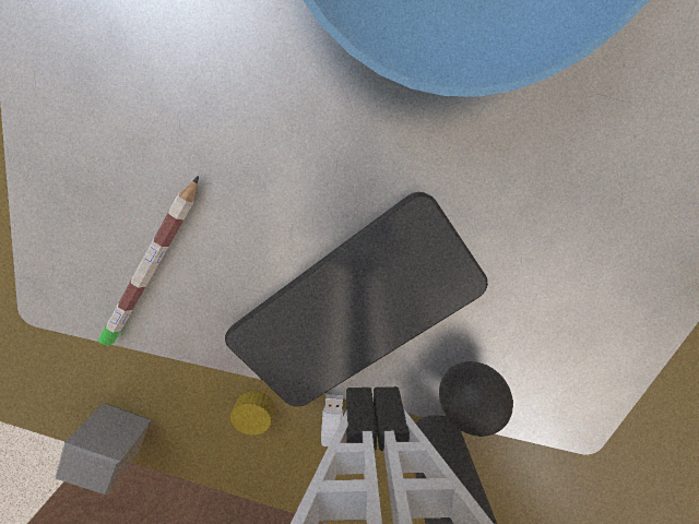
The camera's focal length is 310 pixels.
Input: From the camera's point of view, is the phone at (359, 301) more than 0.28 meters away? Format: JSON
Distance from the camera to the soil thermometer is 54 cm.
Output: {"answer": false}
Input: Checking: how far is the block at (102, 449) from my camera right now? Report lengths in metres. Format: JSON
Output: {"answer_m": 0.198}
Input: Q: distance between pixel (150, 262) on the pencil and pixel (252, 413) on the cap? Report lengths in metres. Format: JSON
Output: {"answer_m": 0.119}
